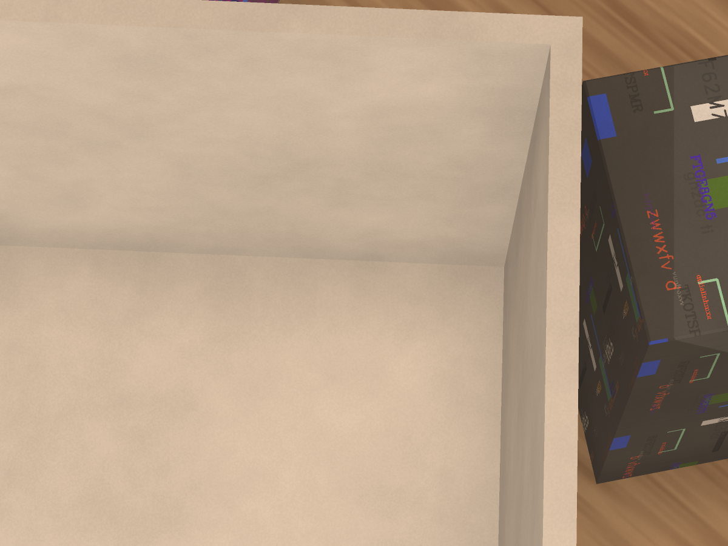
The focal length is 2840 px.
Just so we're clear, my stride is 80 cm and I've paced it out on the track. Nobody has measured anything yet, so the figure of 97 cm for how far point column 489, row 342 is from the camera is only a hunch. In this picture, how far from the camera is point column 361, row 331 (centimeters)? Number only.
113
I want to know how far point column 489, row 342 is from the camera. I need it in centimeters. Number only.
113
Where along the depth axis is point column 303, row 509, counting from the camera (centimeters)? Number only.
111
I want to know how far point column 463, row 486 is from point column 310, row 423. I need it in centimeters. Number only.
7
